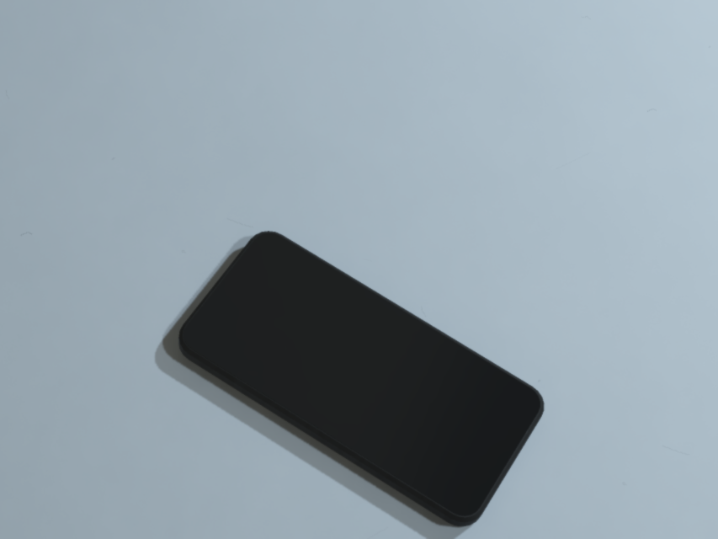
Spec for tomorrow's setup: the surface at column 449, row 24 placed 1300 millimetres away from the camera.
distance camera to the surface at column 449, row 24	708 millimetres.
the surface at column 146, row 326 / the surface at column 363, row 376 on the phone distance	90 millimetres.
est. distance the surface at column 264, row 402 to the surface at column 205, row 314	44 millimetres.
